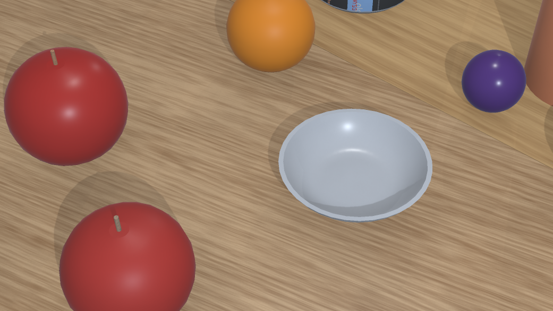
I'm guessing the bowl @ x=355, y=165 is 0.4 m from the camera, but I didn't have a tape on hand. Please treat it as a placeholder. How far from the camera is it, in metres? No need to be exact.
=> Approximately 0.54 m
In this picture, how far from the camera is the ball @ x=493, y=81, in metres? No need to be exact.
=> Approximately 0.55 m
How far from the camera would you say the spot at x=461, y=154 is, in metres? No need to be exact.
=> Approximately 0.55 m
